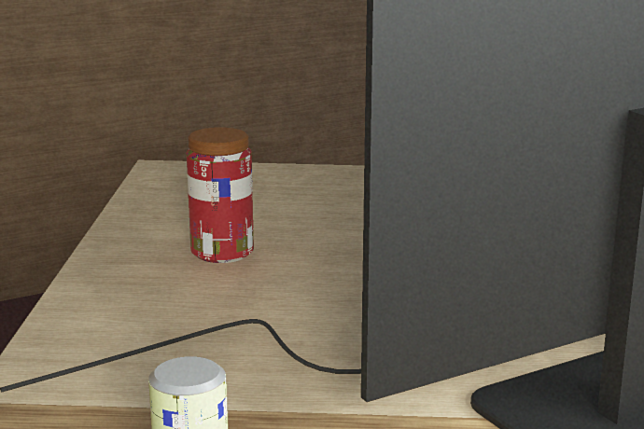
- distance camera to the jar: 1.32 m
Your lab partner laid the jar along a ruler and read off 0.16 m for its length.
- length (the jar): 0.16 m
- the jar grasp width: 0.07 m
